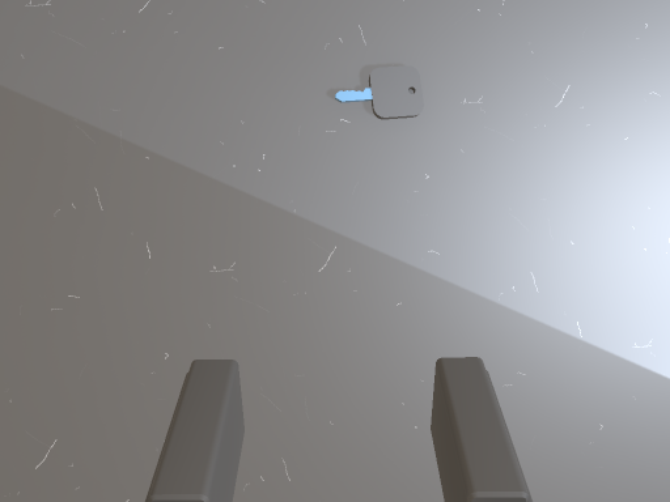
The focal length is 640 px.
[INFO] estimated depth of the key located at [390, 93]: 13.2 inches
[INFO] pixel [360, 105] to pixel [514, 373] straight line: 6.4 inches
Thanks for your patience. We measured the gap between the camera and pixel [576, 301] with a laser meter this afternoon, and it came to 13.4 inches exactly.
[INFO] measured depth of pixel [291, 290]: 12.6 inches
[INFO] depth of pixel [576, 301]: 13.4 inches
